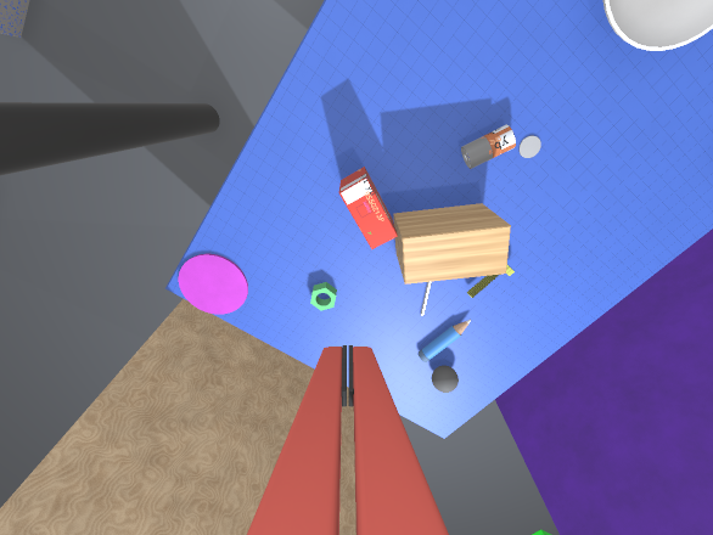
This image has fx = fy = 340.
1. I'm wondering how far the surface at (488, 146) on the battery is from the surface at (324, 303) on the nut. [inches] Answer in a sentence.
The vector from the surface at (324, 303) on the nut to the surface at (488, 146) on the battery has a length of 10.8 inches.
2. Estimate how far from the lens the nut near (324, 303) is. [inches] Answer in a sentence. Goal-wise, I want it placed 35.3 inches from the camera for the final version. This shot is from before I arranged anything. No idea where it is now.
Along the camera's viewing axis, the nut near (324, 303) is 18.1 inches out.
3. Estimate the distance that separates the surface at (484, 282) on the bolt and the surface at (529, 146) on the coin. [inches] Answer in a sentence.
Measured in 3D, the distance from the surface at (484, 282) on the bolt to the surface at (529, 146) on the coin is 6.6 inches.
